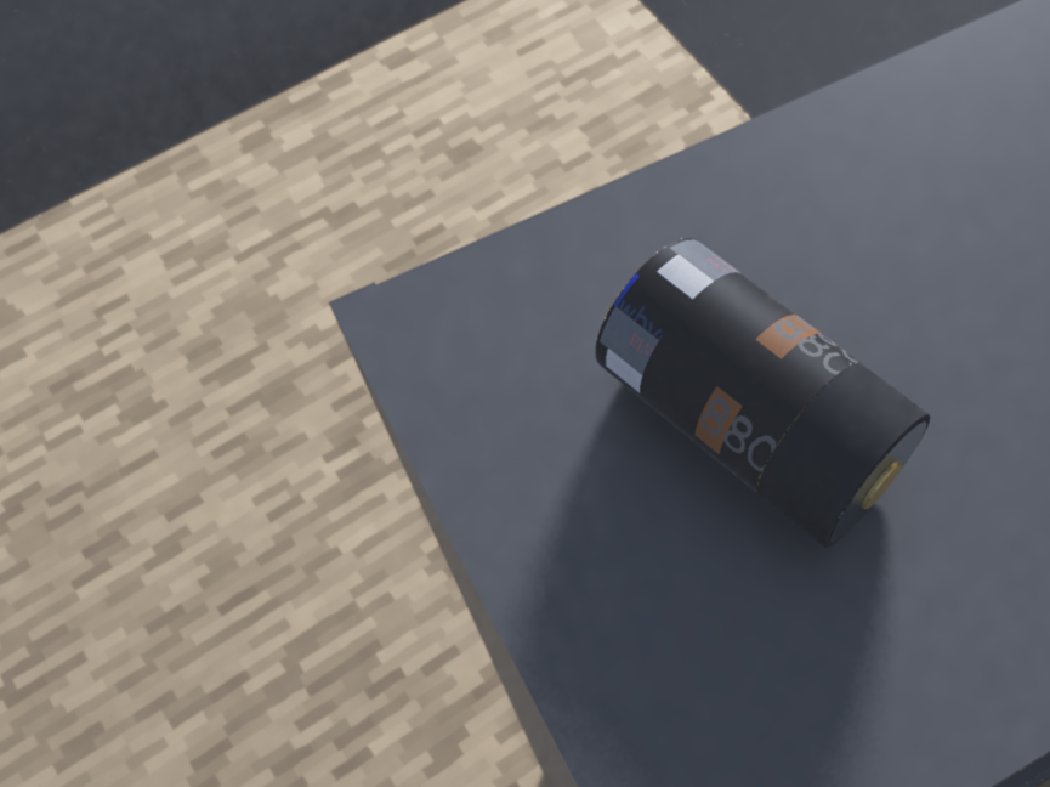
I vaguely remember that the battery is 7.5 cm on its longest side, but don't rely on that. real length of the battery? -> 6.4 cm
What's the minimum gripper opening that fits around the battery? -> 3.2 cm
